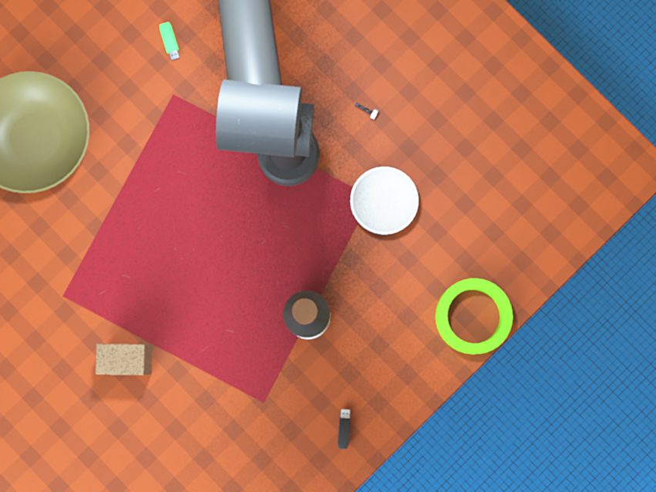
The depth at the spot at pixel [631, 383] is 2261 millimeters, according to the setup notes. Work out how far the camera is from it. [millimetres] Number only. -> 2261
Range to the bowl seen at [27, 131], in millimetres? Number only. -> 1568
